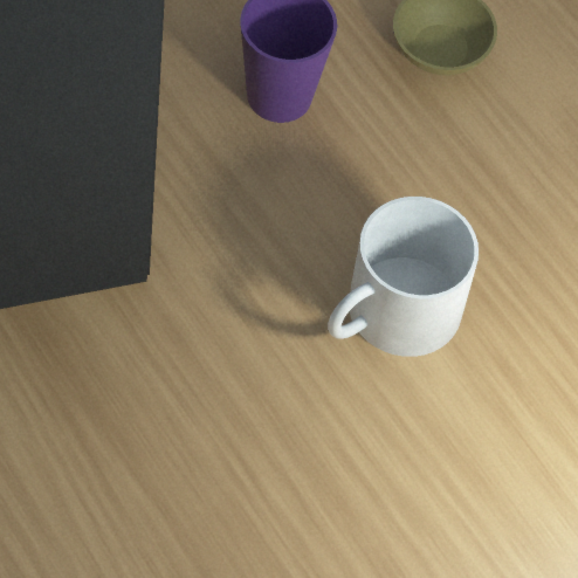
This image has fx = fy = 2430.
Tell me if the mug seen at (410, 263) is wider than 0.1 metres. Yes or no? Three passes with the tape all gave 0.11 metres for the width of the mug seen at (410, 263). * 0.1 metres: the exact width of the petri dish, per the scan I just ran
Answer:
yes
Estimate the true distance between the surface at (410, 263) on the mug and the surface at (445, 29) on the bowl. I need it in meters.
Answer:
0.29 metres
